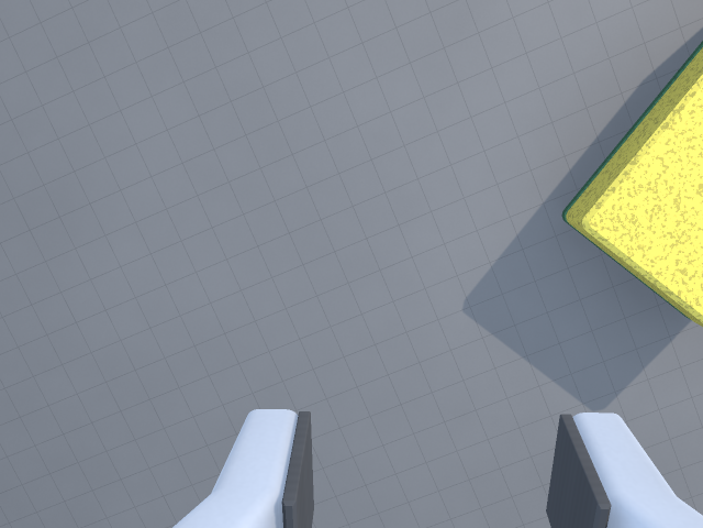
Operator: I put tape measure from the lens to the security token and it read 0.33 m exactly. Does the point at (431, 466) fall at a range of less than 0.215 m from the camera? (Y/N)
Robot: N
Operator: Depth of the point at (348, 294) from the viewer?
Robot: ~0.28 m
